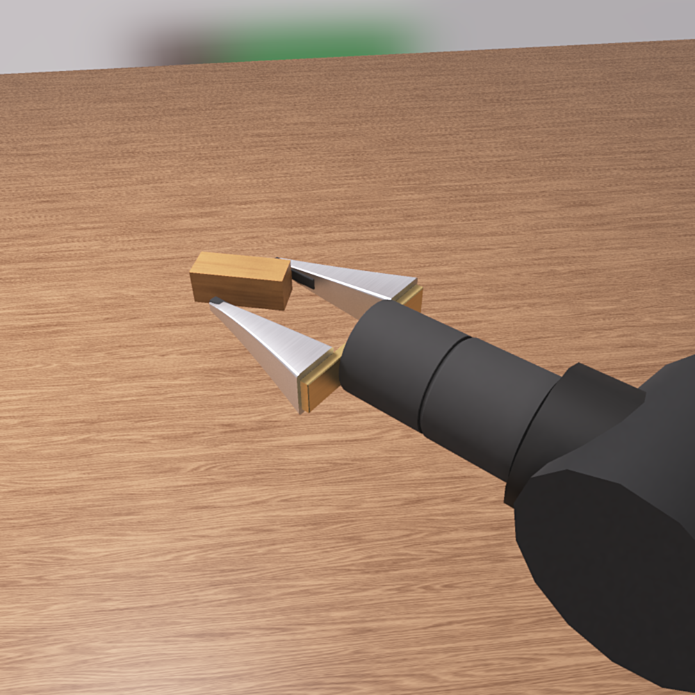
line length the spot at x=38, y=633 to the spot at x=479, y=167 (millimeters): 2333
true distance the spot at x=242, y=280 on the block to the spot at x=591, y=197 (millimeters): 2415
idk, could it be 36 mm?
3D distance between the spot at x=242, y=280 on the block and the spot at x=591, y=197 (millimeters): 2415
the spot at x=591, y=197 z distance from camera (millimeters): 2541
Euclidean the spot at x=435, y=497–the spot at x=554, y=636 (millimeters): 363
